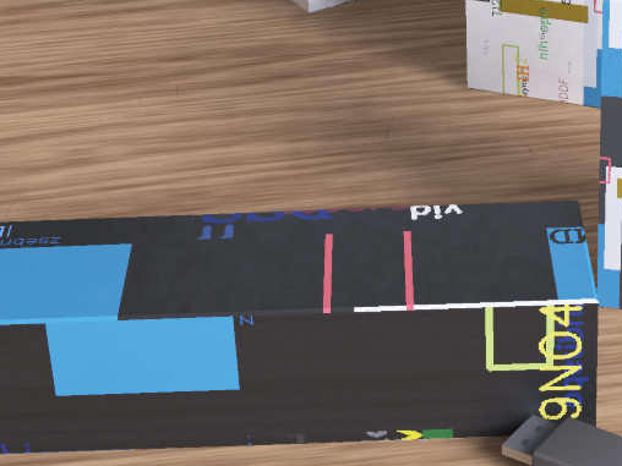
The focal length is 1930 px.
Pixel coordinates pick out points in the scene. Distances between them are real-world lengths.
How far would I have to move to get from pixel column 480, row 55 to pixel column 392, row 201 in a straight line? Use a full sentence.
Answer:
A string stretched from pixel column 480, row 55 to pixel column 392, row 201 would measure 3 inches.
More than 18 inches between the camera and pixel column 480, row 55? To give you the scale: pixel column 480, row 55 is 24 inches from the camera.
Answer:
Yep.
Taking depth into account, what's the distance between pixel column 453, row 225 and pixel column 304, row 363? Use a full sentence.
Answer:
The 3D distance between pixel column 453, row 225 and pixel column 304, row 363 comes to 2.1 inches.
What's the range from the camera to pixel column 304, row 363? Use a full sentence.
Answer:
The camera sees pixel column 304, row 363 at a depth of 17.7 inches.
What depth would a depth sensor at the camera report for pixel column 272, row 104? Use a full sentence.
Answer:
Pixel column 272, row 104 sits 24.3 inches from the camera.
